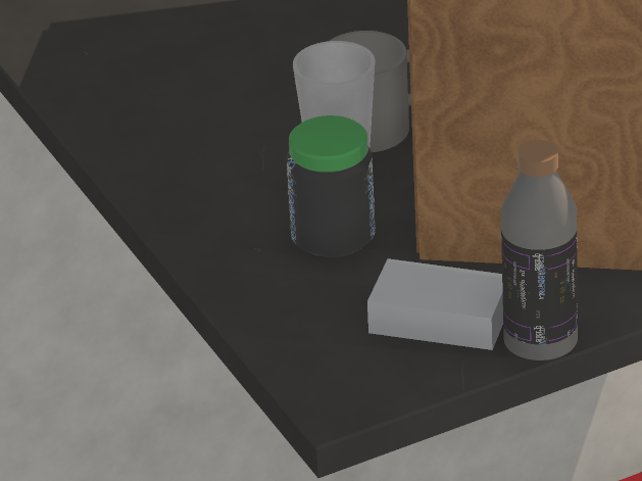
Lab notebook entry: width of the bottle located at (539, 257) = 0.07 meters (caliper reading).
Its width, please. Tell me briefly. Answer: 0.07 meters
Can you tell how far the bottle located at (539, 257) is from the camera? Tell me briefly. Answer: Depth: 3.26 meters.
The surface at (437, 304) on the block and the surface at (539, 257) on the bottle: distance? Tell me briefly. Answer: It comes to 0.14 meters.
